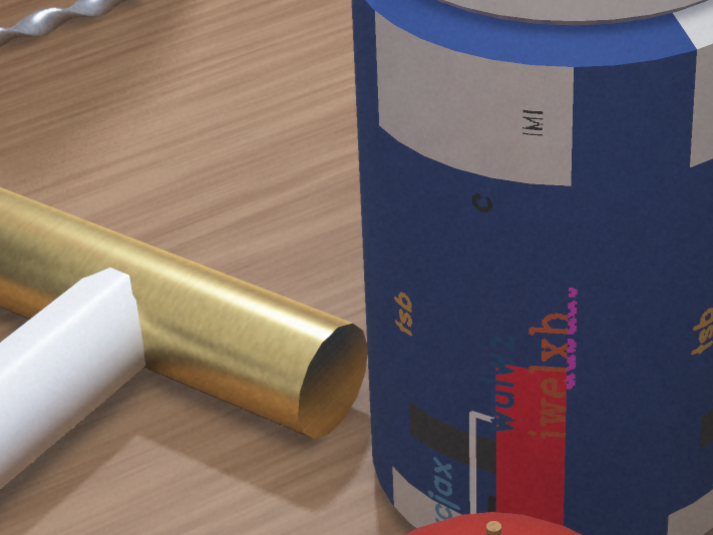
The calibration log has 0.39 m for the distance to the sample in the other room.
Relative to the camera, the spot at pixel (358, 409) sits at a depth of 0.48 m.
